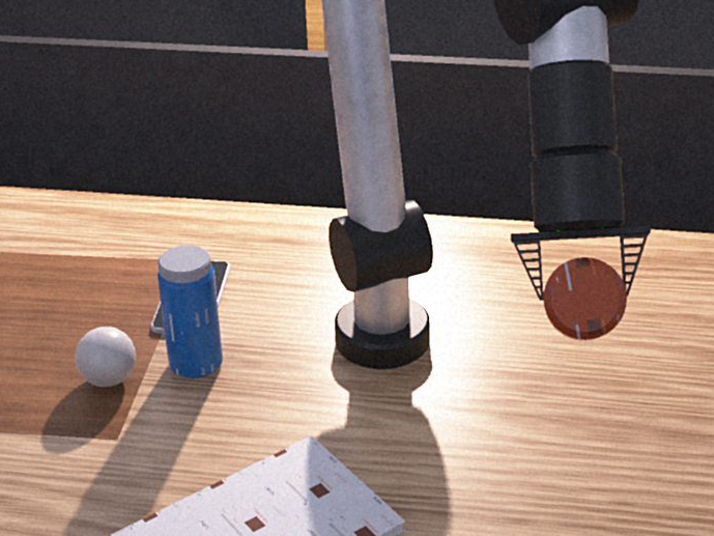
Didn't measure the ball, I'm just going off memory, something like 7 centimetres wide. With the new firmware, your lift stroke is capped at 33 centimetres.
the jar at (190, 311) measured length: 15 centimetres
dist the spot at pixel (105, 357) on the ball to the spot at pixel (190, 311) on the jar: 11 centimetres
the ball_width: 6 centimetres
